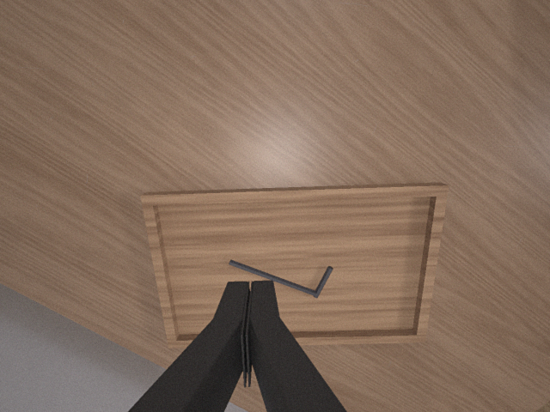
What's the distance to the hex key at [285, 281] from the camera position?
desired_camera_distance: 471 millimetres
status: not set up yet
about 223 millimetres

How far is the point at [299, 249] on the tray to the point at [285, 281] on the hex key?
about 30 millimetres

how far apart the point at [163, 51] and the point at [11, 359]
about 619 millimetres

